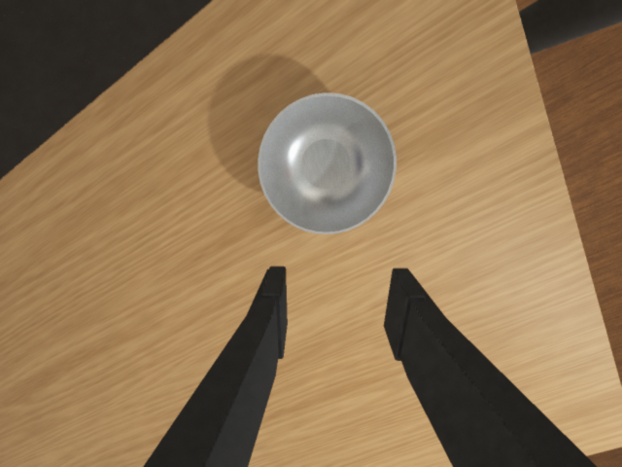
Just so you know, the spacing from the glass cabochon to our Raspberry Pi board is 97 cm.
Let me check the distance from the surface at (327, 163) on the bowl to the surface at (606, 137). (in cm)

approximately 153.7 cm

